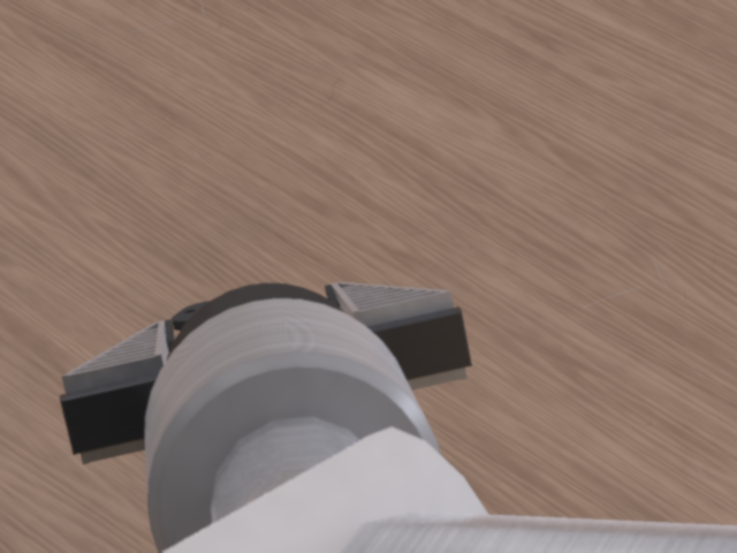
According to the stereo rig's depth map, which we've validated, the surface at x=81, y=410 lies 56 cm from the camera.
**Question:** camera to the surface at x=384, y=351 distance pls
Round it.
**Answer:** About 50 cm.

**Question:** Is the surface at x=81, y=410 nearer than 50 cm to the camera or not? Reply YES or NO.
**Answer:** NO.

